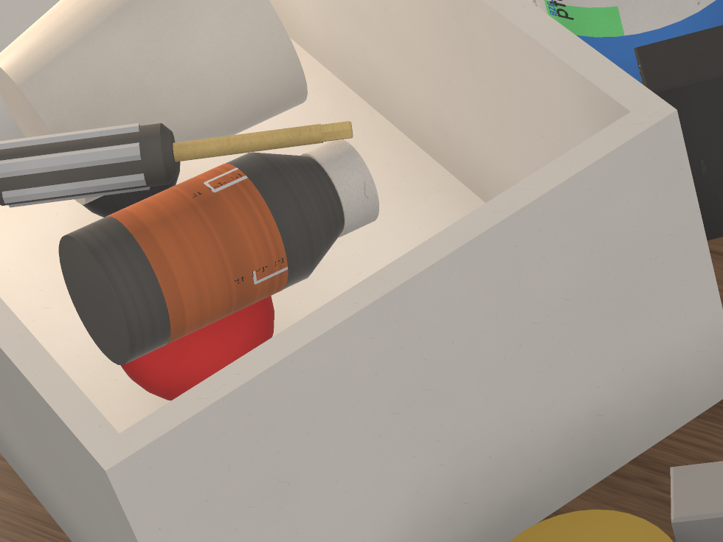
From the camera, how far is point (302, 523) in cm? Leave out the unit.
82.8

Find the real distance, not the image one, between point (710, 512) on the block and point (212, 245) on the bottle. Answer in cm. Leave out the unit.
17.6

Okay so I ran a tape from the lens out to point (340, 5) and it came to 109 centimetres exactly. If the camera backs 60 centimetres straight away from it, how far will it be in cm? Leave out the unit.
169

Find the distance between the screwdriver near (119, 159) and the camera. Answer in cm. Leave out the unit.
97.7

